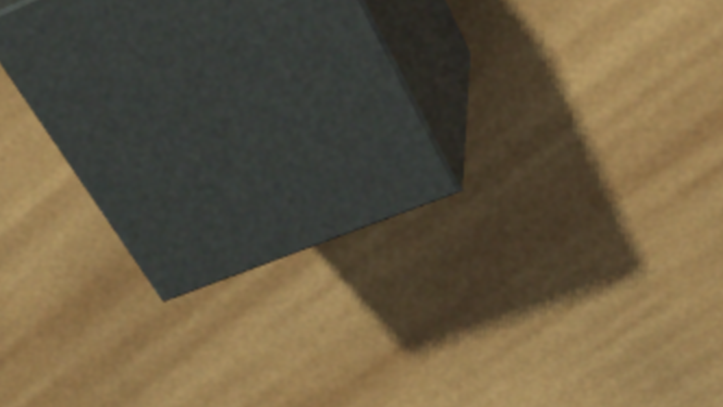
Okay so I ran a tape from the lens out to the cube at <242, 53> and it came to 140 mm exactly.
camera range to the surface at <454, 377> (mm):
212
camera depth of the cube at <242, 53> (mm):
140
